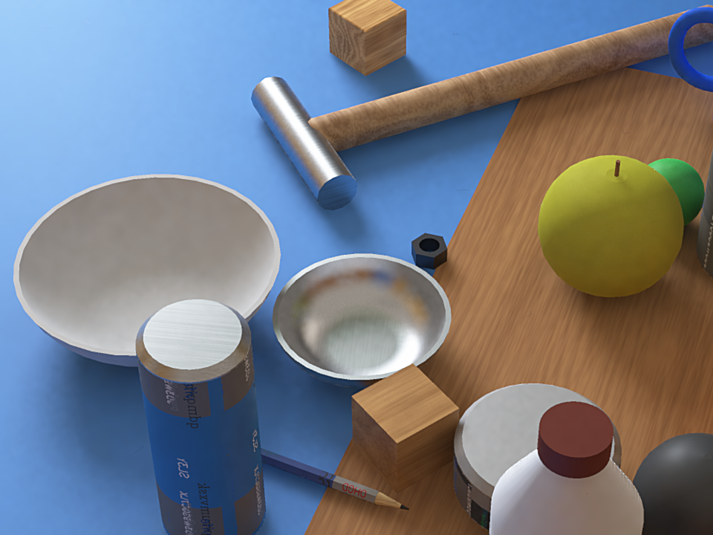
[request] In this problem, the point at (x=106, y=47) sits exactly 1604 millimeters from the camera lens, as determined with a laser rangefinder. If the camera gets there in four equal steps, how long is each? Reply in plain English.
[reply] That comes to 401 millimeters.
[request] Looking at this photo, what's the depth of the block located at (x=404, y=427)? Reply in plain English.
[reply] Relative to the camera, the block located at (x=404, y=427) sits at a depth of 1169 millimeters.
